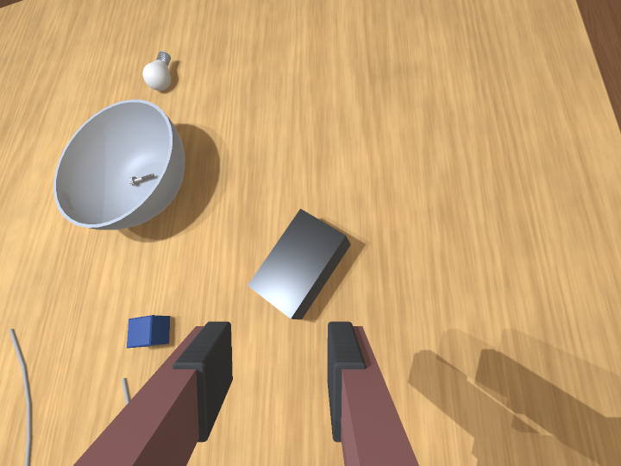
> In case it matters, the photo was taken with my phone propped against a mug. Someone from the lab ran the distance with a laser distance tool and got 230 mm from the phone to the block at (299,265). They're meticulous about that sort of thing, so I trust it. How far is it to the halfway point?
115 mm
